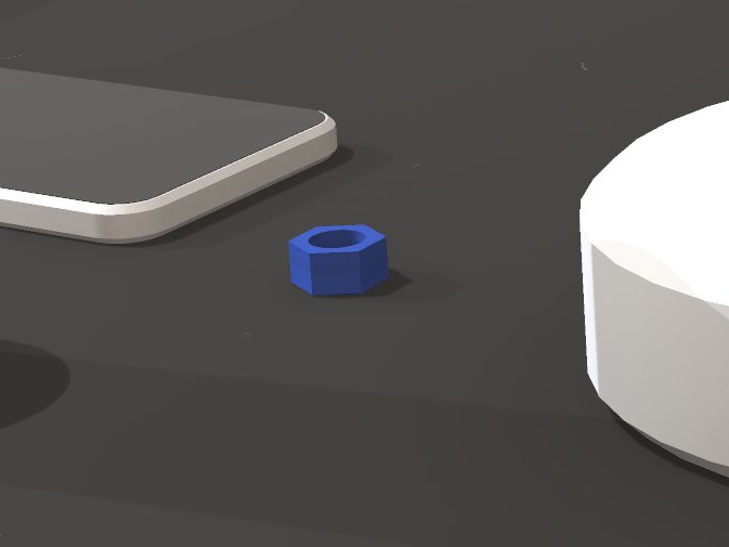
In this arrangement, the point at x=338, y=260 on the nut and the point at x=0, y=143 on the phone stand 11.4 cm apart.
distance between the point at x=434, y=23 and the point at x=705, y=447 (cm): 30
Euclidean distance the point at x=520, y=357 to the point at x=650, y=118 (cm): 14.6
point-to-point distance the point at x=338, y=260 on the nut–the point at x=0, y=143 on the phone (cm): 11.4
